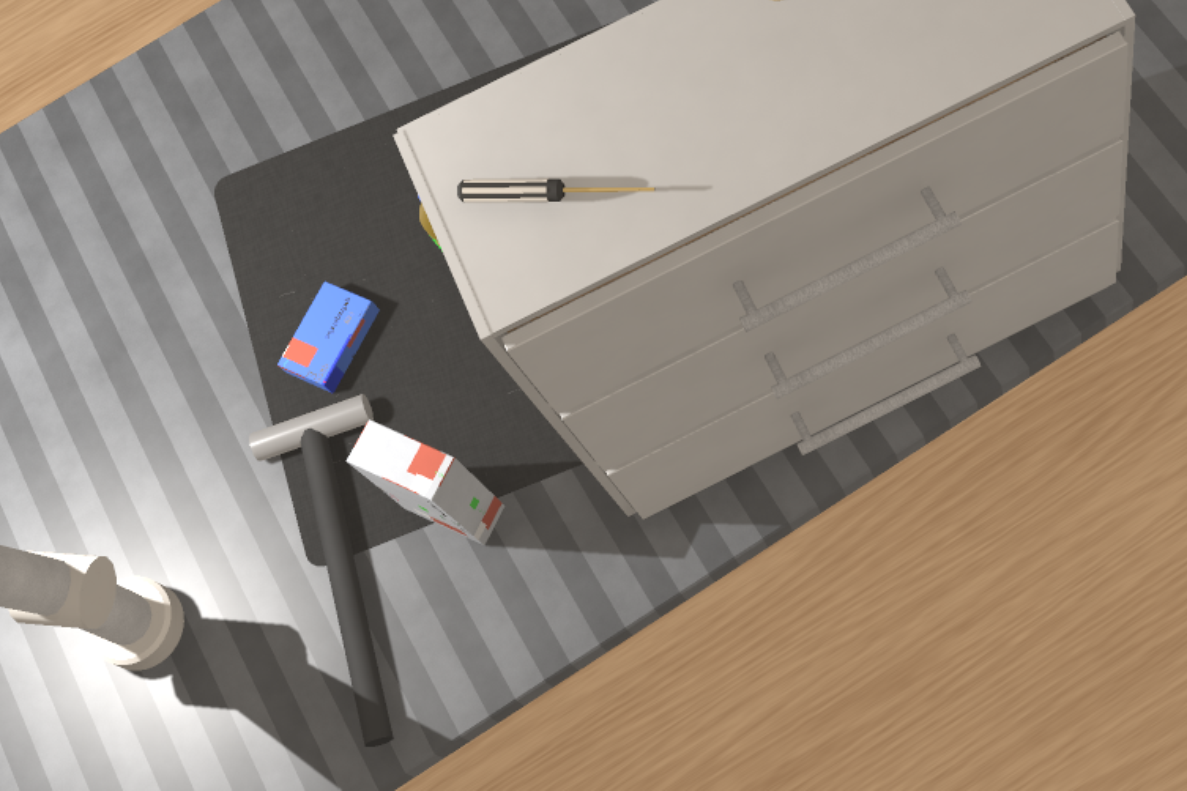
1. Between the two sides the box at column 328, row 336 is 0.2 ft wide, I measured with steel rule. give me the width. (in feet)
0.2 ft
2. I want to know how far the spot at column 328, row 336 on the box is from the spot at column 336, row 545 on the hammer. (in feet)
about 0.7 ft
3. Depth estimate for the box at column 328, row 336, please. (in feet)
about 5.8 ft
